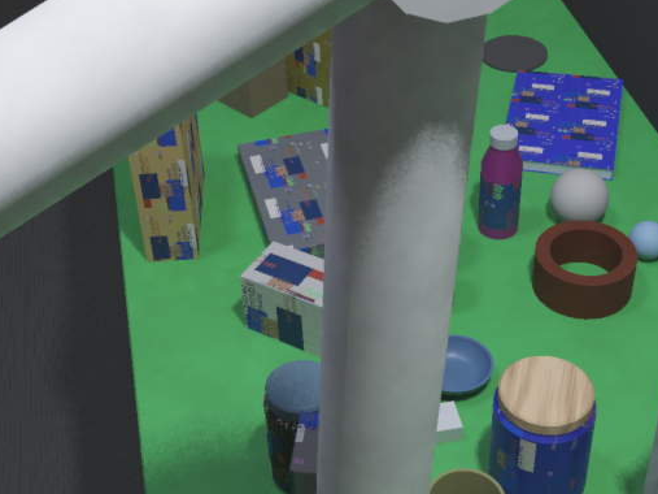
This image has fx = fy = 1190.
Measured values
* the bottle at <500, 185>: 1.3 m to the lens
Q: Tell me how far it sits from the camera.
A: 1.3 m.
